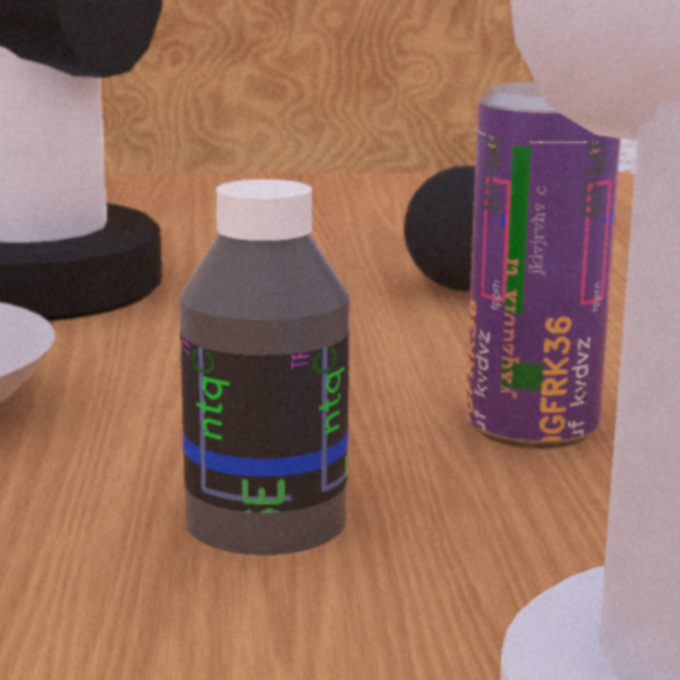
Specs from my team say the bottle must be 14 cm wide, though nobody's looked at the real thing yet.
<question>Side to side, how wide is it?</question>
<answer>about 5.3 cm</answer>
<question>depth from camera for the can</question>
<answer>about 50.5 cm</answer>
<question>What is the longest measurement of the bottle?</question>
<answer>about 11.9 cm</answer>
